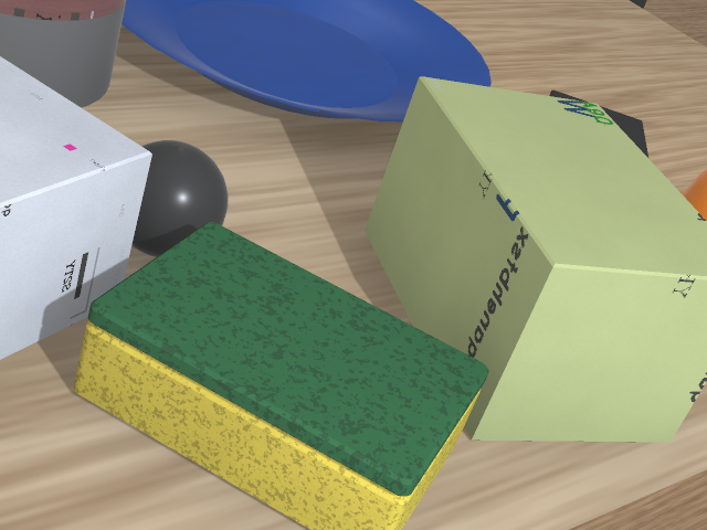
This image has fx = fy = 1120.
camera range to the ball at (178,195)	0.36 m
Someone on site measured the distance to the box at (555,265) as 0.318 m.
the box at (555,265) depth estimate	0.318 m
